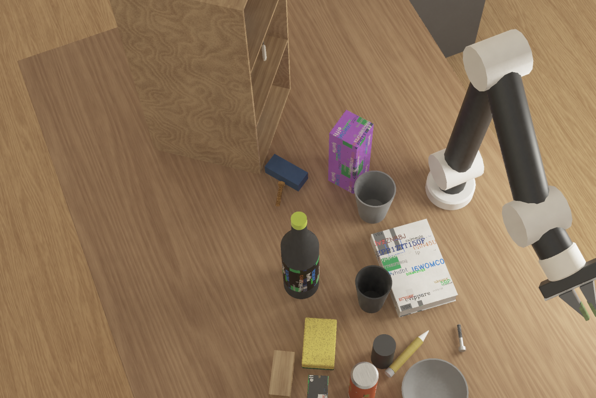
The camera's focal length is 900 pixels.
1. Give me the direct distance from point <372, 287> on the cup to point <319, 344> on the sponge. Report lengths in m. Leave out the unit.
0.17
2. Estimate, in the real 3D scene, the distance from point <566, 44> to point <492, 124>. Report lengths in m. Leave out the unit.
0.43
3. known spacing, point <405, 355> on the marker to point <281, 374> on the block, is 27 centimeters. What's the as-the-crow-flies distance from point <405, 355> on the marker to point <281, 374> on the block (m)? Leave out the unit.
0.27
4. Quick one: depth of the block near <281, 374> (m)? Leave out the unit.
1.9
